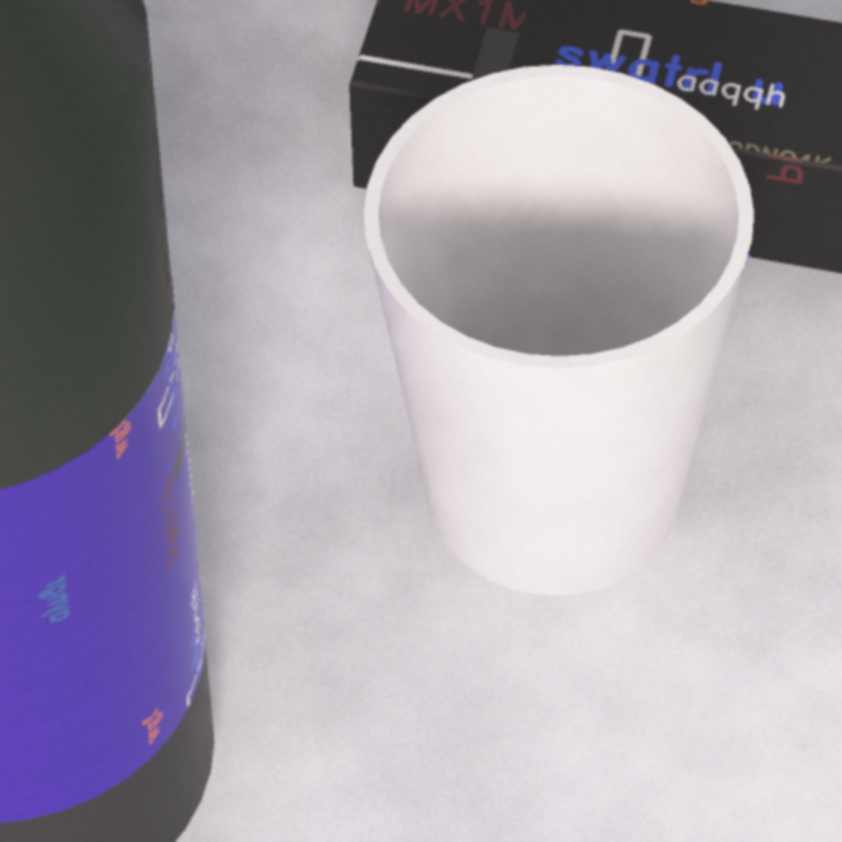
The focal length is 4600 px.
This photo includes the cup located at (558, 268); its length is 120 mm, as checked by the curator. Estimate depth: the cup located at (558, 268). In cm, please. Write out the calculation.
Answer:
Physical size = 12.0 cm (your figure)
Endpoints: (466, 562), (598, 68)
Apparent size = sqrt((598 - 466)**2 + (562 - 68)**2) = 511 px
Depth = focal length * physical size / apparent size = 4600 * 12.0 / 511 = 108.0 cm
